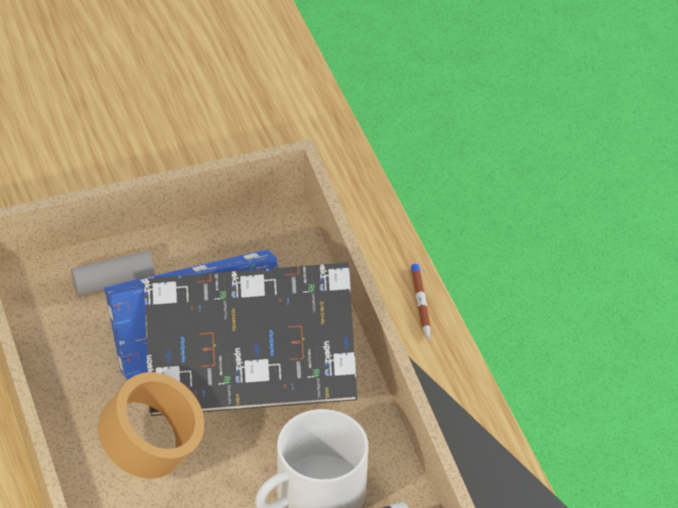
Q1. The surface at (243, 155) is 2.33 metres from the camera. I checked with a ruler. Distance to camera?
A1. 2.33 metres

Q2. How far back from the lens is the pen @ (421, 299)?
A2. Approx. 2.29 metres

